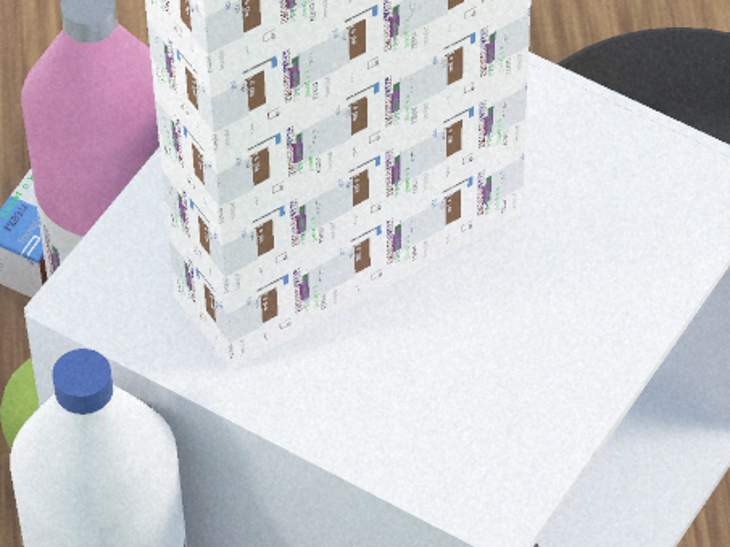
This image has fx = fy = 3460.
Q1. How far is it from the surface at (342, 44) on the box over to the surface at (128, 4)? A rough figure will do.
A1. around 2 feet

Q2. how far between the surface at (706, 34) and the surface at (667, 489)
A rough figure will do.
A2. around 1 foot

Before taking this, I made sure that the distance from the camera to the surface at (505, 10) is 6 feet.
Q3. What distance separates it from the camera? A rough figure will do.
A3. 6 feet

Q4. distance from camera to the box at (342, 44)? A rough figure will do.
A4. around 6 feet

